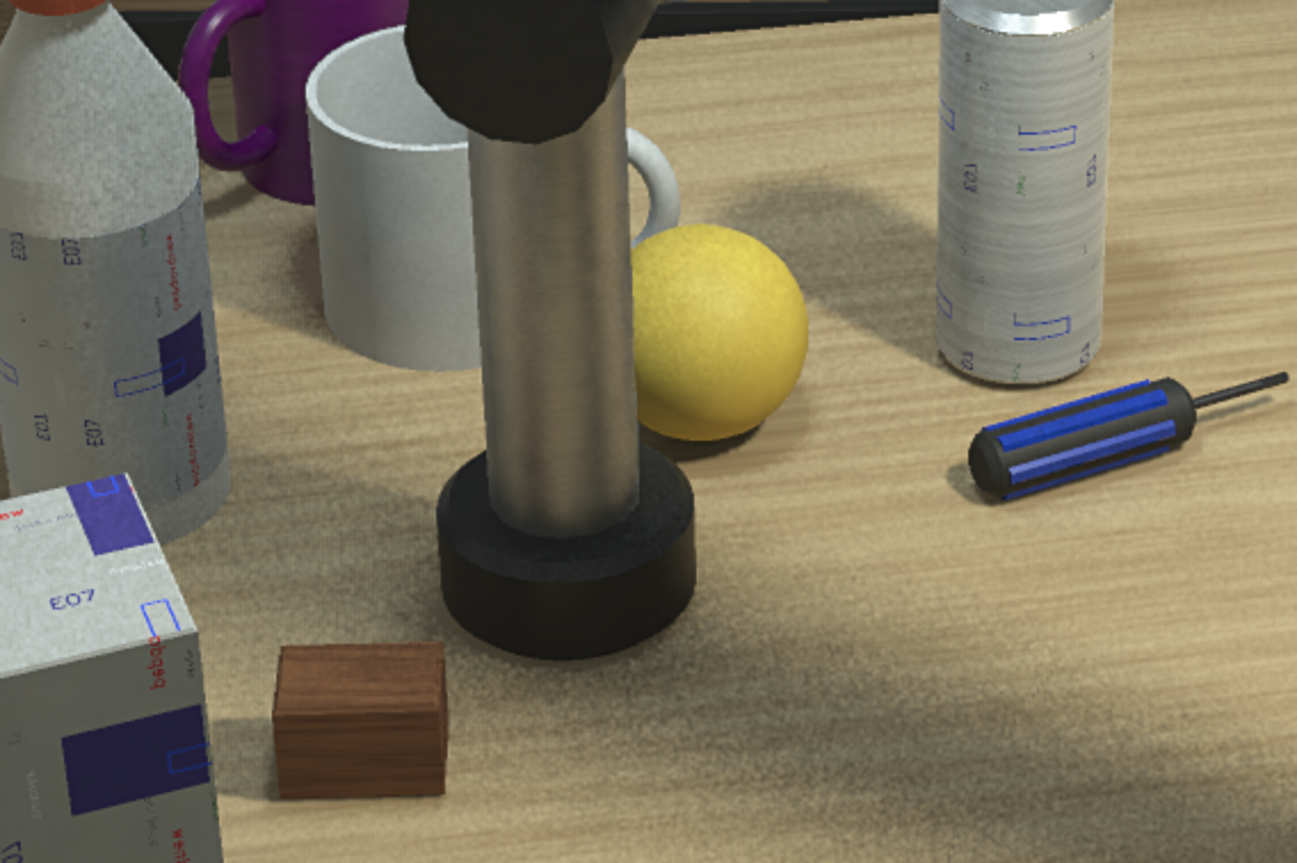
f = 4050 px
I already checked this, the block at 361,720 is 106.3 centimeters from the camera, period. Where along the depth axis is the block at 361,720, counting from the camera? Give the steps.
Distance from the camera = 106.3 cm, as given
No estimate is needed, so the answer is 106.3 cm.
